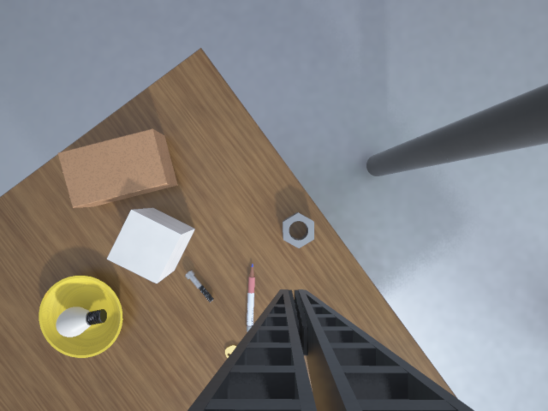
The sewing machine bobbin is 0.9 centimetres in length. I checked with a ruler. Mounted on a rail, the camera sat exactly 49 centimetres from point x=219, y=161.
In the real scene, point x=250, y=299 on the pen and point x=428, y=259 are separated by 137.7 centimetres, point to point.
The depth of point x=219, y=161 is 49 centimetres.
